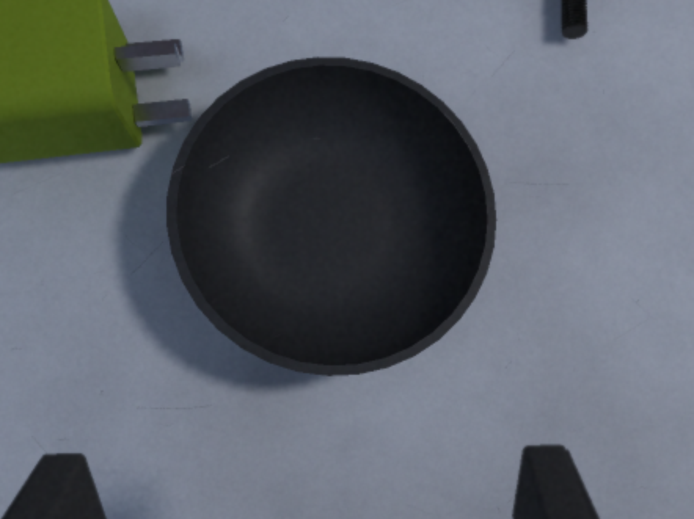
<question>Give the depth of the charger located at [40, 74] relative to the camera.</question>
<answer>Approximately 18 centimeters.</answer>
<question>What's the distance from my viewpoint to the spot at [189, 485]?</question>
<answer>Approximately 20 centimeters.</answer>
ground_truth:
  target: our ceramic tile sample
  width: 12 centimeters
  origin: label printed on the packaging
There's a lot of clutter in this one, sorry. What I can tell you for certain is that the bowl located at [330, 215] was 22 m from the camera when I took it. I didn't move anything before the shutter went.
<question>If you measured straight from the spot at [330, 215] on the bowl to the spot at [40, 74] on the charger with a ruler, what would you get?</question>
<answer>Approximately 10 centimeters.</answer>
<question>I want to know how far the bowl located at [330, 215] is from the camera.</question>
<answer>About 22 centimeters, going by the photo. Is 22 m a typo?</answer>
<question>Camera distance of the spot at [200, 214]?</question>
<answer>Approximately 20 centimeters.</answer>
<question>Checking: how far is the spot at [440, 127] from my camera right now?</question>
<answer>Approximately 21 centimeters.</answer>
